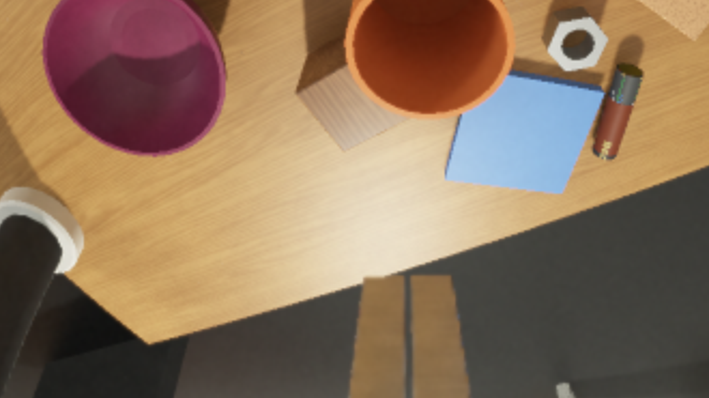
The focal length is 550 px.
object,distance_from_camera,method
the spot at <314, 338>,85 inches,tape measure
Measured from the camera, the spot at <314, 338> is 85 inches away.
